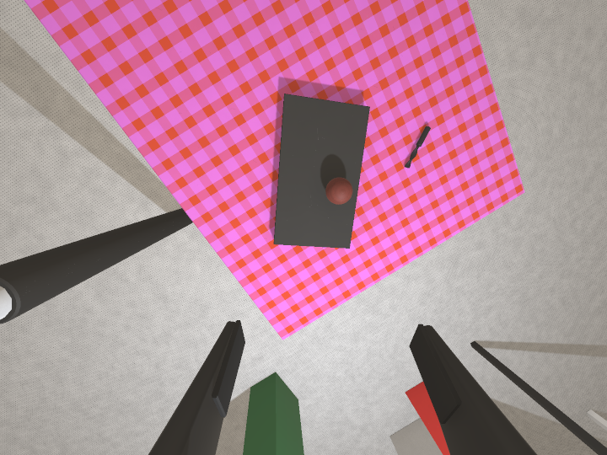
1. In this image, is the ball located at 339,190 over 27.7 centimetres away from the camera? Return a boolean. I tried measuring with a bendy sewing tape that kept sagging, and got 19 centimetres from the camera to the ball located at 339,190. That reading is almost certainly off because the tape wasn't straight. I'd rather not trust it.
True
